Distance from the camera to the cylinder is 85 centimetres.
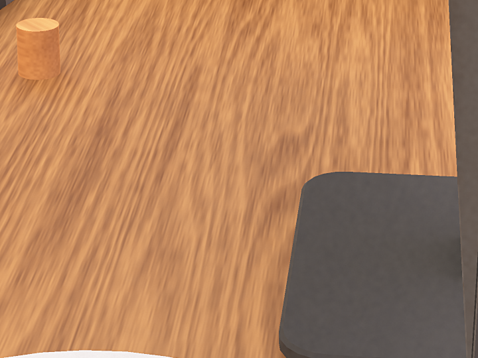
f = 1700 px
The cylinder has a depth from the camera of 85 centimetres.
